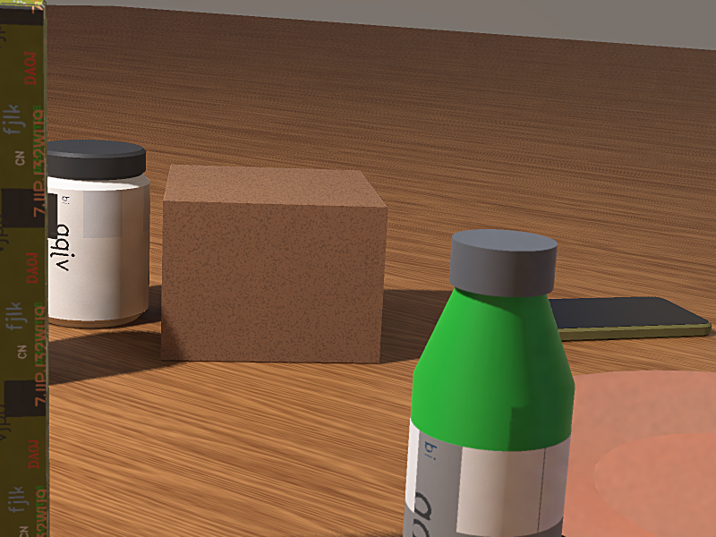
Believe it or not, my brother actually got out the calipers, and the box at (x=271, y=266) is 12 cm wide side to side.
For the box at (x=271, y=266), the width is 12 cm.
